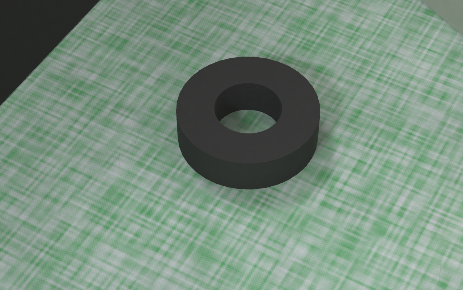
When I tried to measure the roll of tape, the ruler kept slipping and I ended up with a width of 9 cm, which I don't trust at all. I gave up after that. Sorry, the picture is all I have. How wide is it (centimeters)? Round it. 7 cm
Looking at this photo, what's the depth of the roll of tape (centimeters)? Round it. 50 cm
